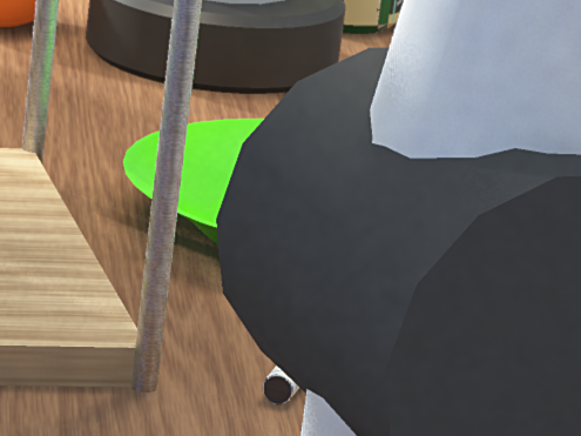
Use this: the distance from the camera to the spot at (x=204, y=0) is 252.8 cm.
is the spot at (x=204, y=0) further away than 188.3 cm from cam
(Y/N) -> Y
